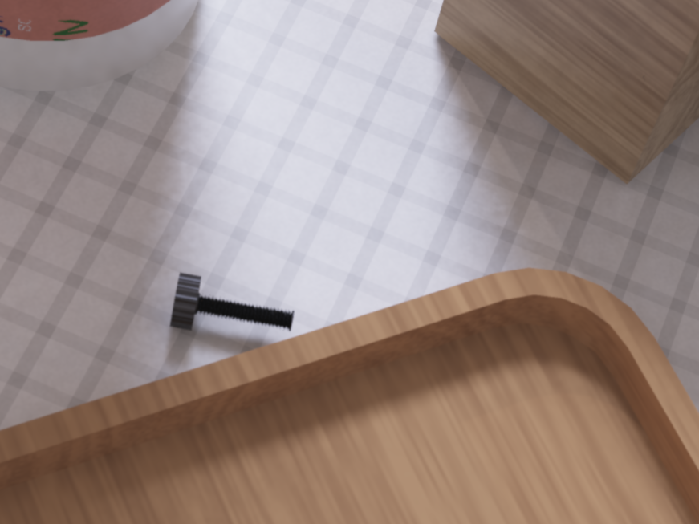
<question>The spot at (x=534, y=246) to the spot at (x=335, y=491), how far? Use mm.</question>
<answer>66 mm.</answer>
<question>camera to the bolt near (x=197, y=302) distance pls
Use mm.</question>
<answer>348 mm.</answer>
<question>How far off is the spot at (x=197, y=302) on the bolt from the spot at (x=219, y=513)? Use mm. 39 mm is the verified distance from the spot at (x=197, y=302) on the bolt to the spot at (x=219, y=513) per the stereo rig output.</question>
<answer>39 mm.</answer>
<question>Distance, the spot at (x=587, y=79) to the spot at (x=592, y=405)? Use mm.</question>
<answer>62 mm.</answer>
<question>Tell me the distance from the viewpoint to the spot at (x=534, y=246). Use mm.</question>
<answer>377 mm.</answer>
